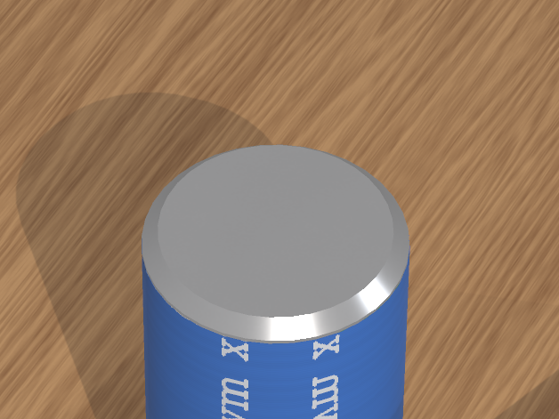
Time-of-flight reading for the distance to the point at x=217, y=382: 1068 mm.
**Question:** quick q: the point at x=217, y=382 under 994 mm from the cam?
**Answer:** no

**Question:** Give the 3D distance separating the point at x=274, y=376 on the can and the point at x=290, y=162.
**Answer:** roughly 59 mm

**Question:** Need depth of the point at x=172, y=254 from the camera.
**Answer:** roughly 1066 mm

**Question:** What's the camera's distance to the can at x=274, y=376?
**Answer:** roughly 1062 mm

